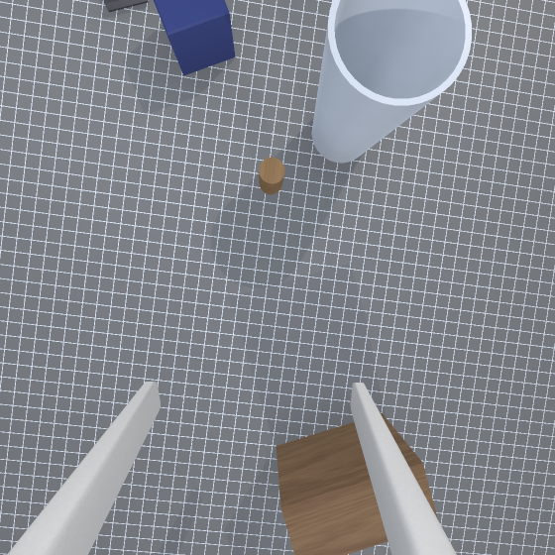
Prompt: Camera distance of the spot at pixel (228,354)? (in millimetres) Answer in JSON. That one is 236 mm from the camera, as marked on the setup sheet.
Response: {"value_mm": 236}

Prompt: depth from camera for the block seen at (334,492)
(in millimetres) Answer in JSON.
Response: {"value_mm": 180}

